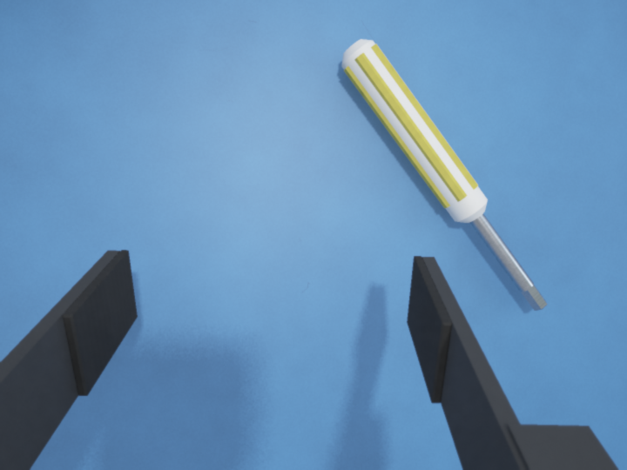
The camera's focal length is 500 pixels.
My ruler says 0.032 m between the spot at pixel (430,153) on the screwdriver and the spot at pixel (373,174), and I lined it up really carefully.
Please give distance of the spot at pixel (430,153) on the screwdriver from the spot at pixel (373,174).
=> 0.032 m
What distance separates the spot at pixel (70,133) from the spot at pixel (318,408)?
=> 0.182 m
